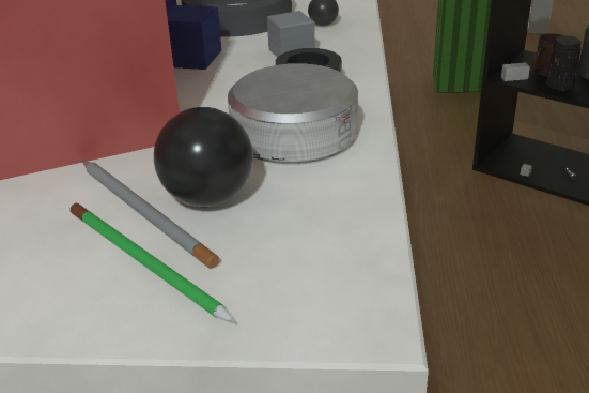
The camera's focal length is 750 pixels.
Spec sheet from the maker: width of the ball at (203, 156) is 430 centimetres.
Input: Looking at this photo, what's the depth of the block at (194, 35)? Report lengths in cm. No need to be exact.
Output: 59 centimetres
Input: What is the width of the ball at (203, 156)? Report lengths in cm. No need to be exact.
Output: That 430 centimetres doesn't fit this picture. I'd estimate 5 centimetres.
